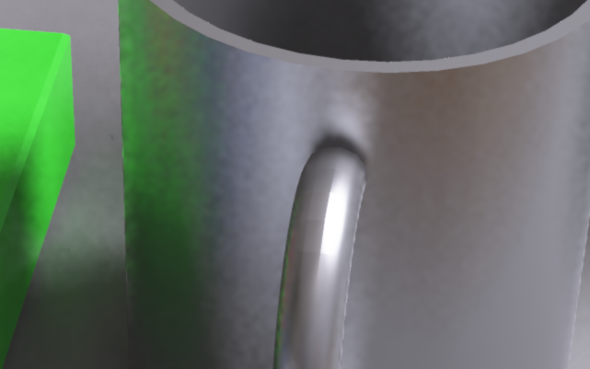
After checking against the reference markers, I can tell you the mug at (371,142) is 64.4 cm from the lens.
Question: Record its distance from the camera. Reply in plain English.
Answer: Depth: 64.4 cm.

